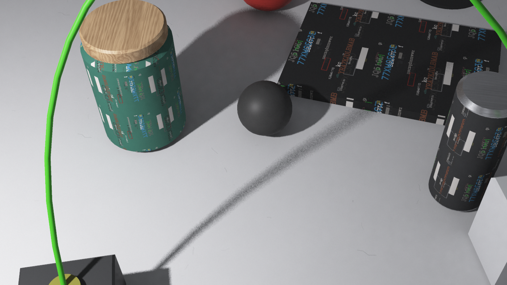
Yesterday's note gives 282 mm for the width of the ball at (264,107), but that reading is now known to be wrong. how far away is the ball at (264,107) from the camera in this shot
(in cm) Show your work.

Physical span ≈ 5.5 cm
Endpoints: (237, 107), (292, 107)
Apparent span = 292 − 237 = 55 px
Focal length ≈ 620 px
Depth = focal length × physical span / apparent span = 620 × 5.5 / 55 = 62.0 cm
